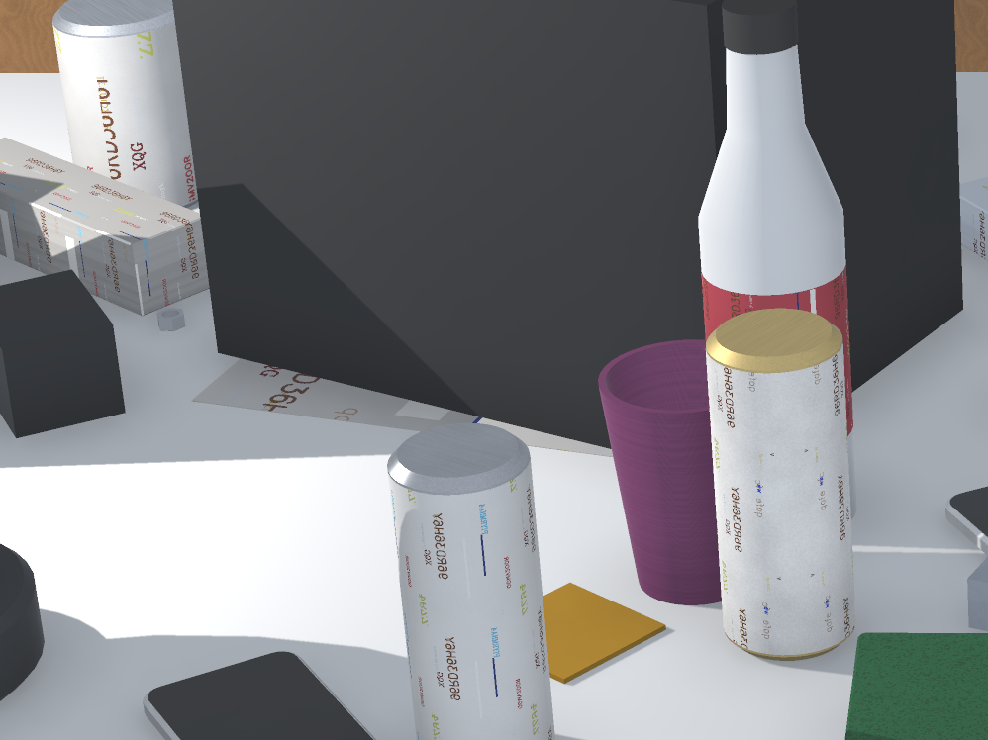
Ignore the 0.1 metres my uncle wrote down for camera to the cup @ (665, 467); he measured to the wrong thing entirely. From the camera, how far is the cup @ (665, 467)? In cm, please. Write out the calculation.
Real span ≈ 10.7 cm
Edge pixels: (651, 345), (666, 601)
Span in the image = √((666 − 651)² + (601 − 345)²) = 256 px
Focal length ≈ 3560 px
Depth = focal length × real span ÷ span in the image = 3560 × 10.7 ÷ 256 = 148.8 cm
